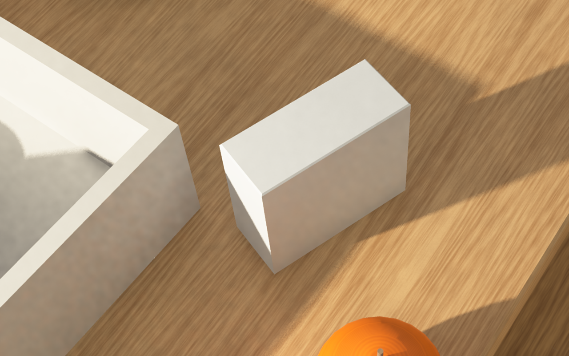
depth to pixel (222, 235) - 512 millimeters.
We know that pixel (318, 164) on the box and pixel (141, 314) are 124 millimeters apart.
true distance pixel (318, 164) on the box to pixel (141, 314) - 124 millimeters.
